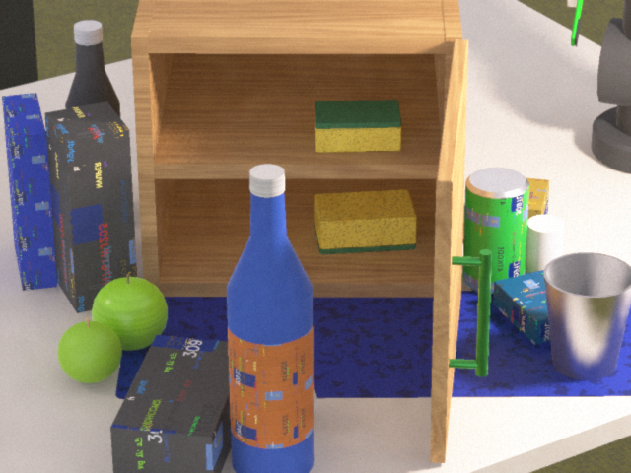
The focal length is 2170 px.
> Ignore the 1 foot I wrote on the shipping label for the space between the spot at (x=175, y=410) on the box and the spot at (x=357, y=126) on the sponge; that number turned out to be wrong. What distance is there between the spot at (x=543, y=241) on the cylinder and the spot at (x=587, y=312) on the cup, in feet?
~0.6 feet
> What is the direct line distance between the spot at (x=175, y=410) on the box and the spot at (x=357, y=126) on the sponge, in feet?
~1.3 feet
